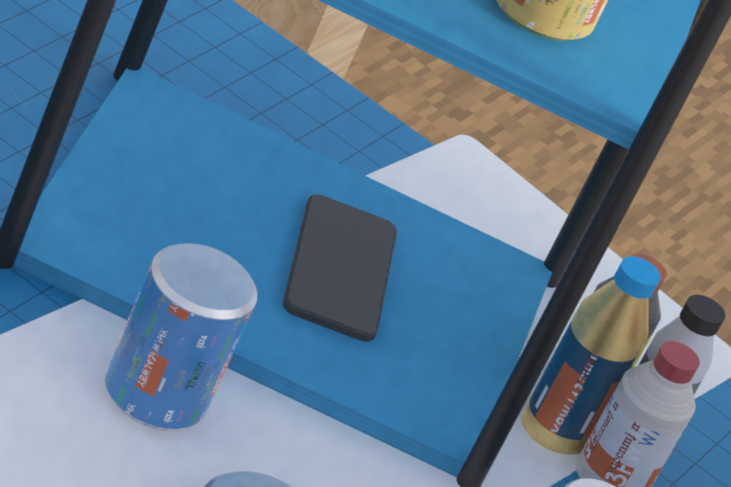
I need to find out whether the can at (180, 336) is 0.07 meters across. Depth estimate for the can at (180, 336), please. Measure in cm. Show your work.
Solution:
Real size ≈ 7.3 cm
Edge pixels: (129, 315), (230, 358)
Size in the image = sqrt((230 - 129)^2 + (358 - 315)^2) = 110 px
Focal length ≈ 3150 px
Depth = focal length * real size / size in the image = 3150 * 7.3 / 110 = 209.0 cm
